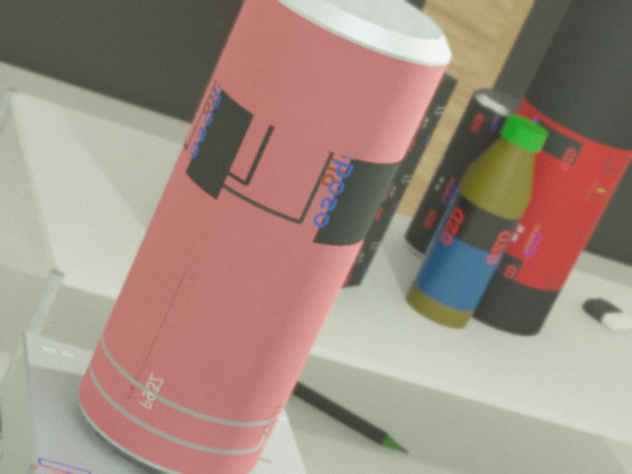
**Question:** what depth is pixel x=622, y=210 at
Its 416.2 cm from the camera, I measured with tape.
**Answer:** 416.2 cm

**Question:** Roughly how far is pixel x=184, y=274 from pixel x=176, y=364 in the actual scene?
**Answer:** about 2.4 cm

